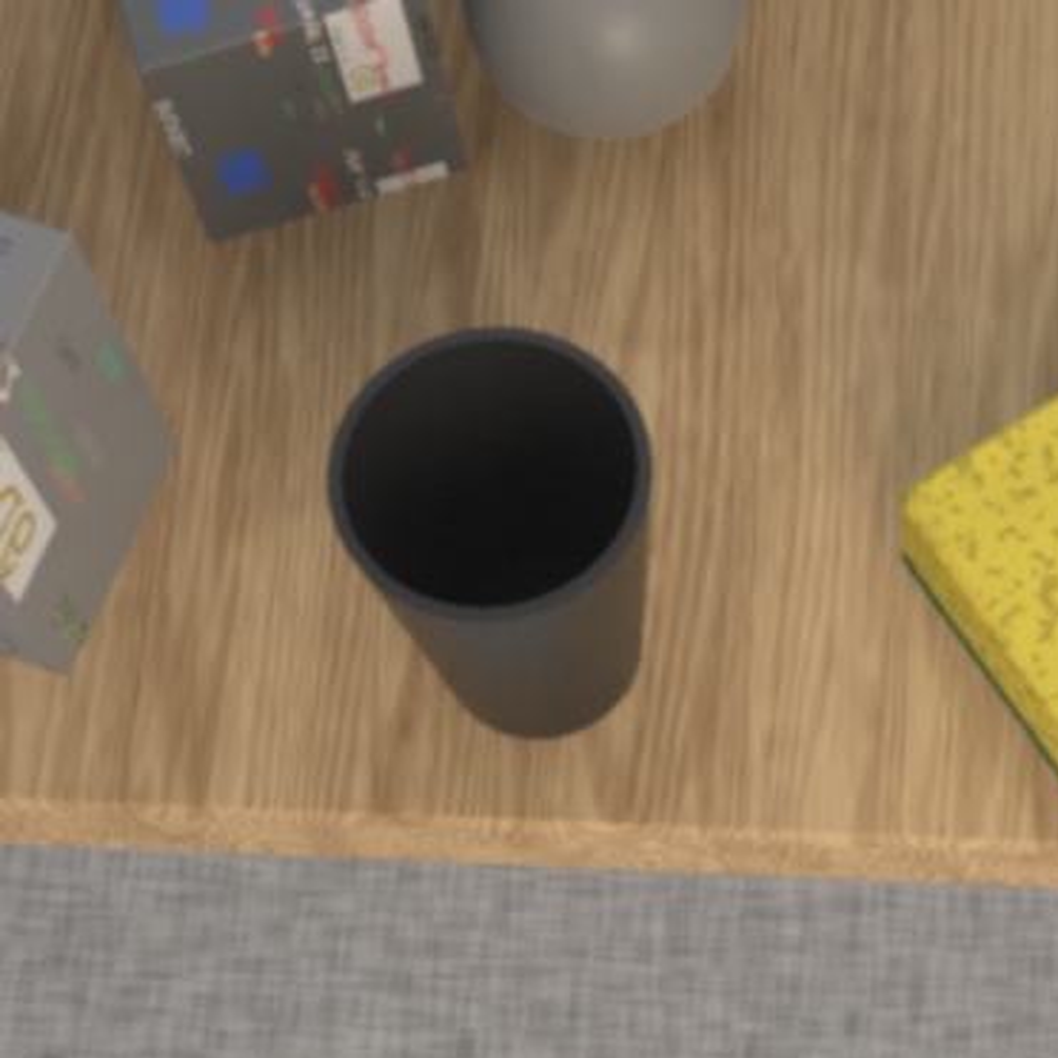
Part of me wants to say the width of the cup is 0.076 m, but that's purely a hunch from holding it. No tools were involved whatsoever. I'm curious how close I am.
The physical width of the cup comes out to 0.063 m.
